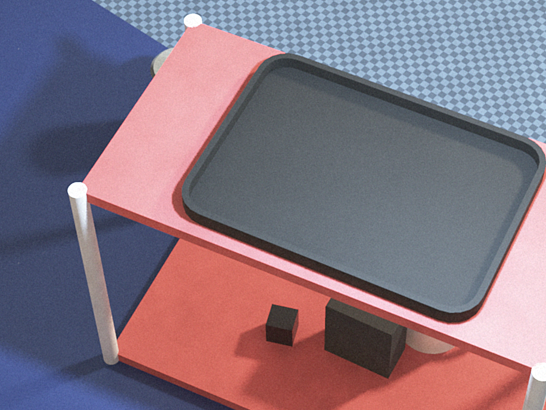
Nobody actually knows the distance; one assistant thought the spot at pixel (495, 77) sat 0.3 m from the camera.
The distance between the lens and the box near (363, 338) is 1.6 m.
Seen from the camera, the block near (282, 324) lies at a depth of 1.6 m.
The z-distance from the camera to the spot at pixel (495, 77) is 3 m.
